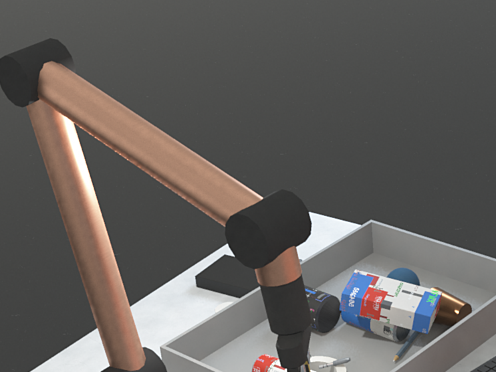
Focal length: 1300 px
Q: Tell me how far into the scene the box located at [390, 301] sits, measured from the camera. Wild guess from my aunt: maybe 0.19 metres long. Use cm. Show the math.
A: Physical span ≈ 17.4 cm
Endpoints: (344, 288), (436, 313)
Apparent span = √((436 − 344)² + (313 − 288)²) = 95 px
Distance = focal length × physical span / apparent span = 1300 × 17.4 / 95 = 238.1 cm
